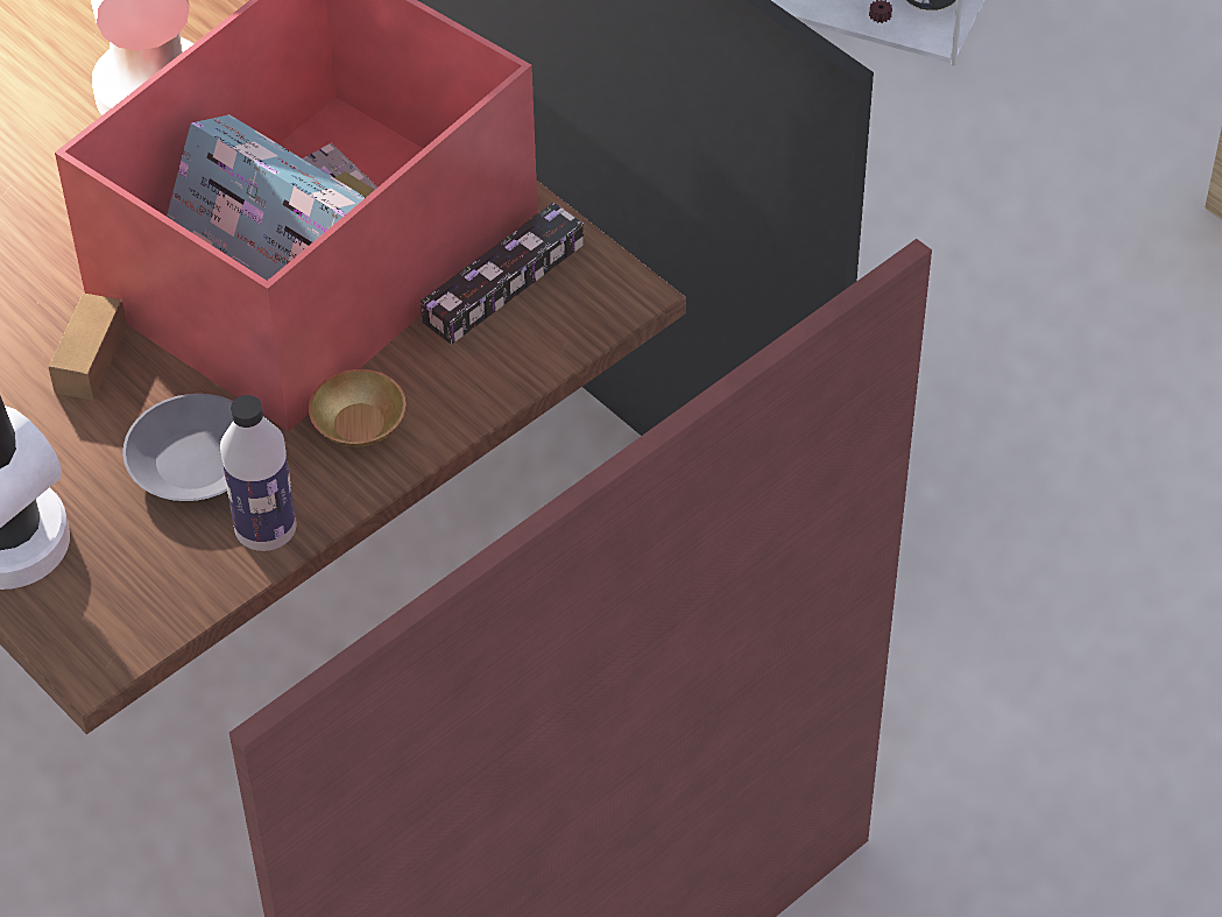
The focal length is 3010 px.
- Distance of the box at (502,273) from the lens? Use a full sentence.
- The box at (502,273) is at a depth of 10.5 ft.
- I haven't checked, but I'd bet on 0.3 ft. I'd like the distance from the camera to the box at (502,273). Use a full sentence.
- The box at (502,273) sits 10.5 ft from the camera.
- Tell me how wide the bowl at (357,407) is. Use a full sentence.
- The bowl at (357,407) measures 0.3 ft across.
